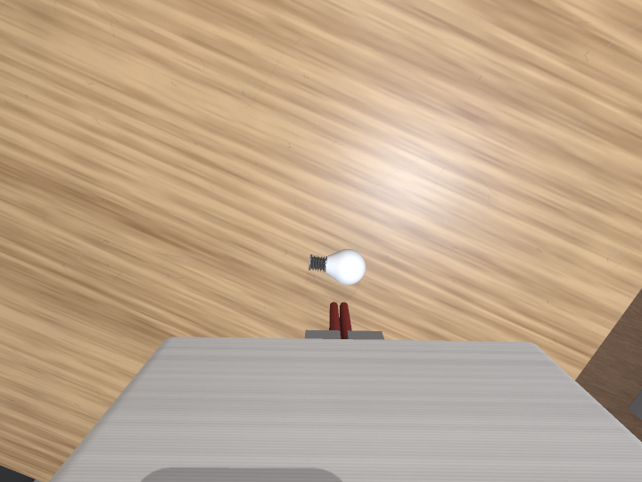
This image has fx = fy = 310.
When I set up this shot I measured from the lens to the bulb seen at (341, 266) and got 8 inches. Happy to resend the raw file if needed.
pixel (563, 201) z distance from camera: 8 inches
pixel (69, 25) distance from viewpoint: 8 inches
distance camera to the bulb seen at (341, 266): 8 inches
